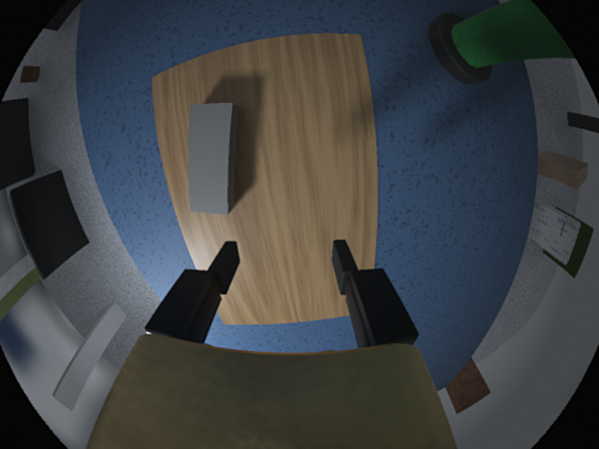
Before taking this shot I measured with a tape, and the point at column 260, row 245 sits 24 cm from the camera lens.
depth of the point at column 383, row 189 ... 22 cm
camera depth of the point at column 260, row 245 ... 24 cm
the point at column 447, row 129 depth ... 18 cm
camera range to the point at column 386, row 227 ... 24 cm
